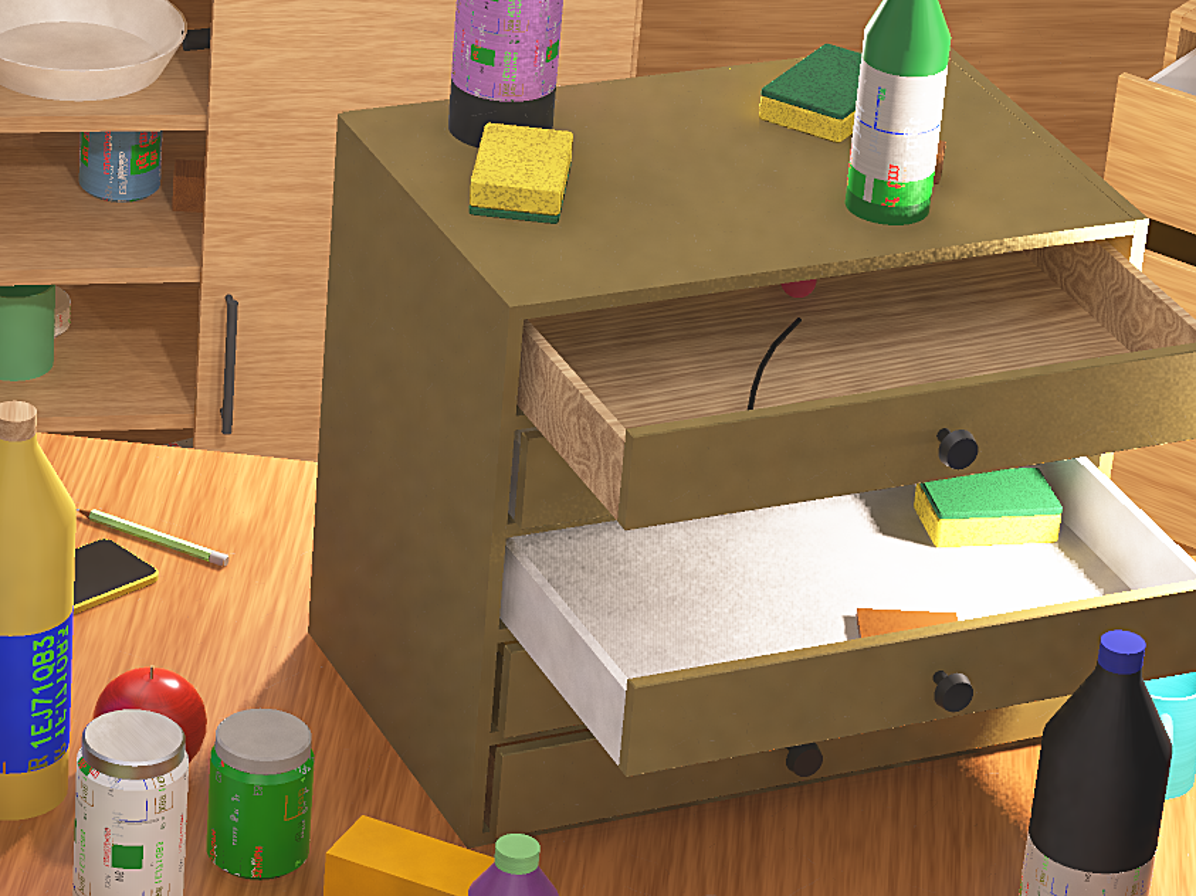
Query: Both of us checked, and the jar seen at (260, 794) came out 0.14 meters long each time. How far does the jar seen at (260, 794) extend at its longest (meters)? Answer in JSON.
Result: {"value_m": 0.14}
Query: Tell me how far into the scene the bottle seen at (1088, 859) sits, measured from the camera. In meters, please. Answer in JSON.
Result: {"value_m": 3.77}
